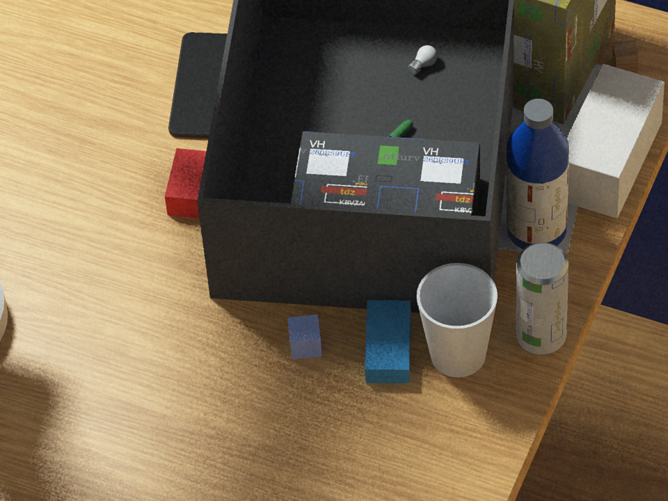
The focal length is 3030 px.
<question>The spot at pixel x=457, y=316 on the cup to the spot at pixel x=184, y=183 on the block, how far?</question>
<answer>I get 0.34 meters.</answer>
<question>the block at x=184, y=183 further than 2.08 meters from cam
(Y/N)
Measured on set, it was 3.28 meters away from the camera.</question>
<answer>Y</answer>
